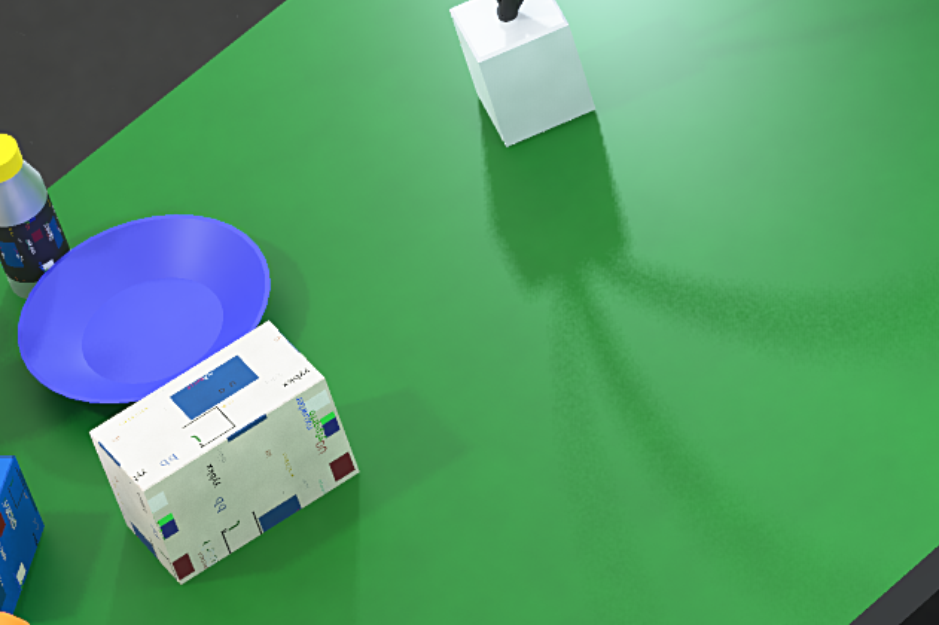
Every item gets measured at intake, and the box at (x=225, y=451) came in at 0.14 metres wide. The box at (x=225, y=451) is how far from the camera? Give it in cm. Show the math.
Physical span = 14.0 cm (your figure)
Endpoints: (124, 514), (327, 387)
Apparent span = sqrt((327 - 124)^2 + (514 - 387)^2) = 239 px
Focal length: about 6400 px
Distance = focal length * physical span / apparent span = 6400 * 14.0 / 239 = 374.9 cm
